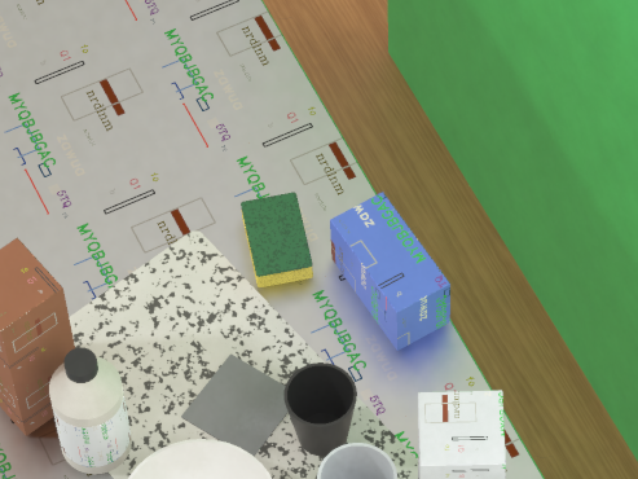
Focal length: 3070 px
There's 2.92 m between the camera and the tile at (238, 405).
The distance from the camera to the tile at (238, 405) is 2.92 m.
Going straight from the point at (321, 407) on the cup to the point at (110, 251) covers 0.28 m.
